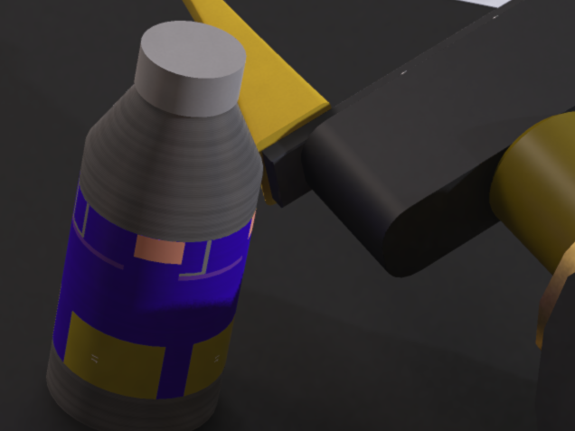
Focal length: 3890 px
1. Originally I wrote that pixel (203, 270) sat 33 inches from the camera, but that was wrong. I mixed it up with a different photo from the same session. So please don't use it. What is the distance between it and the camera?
Around 43.7 inches
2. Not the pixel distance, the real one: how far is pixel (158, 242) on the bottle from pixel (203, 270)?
Around 0.7 inches
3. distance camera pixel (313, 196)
Around 49.6 inches
